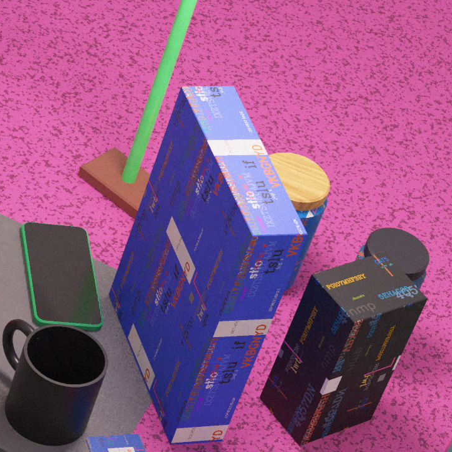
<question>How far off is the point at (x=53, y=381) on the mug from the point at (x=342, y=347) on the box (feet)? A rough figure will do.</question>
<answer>1 ft</answer>
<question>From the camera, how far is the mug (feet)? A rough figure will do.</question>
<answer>7 ft</answer>
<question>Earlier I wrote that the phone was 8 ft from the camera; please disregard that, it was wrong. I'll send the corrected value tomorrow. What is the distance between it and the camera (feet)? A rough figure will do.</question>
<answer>7 ft</answer>
